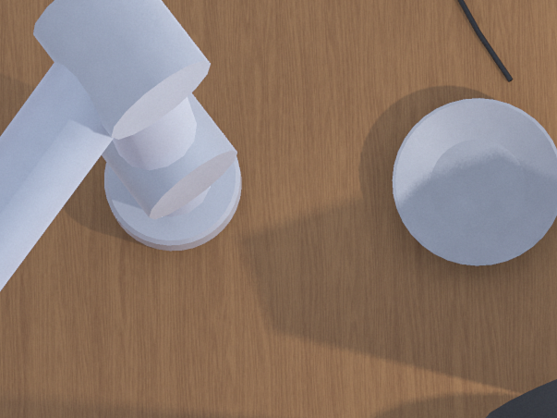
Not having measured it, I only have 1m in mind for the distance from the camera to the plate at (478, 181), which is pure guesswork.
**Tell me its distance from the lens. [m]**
Around 3.2m.

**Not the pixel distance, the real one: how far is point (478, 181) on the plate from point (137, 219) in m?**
That's roughly 0.33m.

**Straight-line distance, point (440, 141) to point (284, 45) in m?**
I get 0.18m.

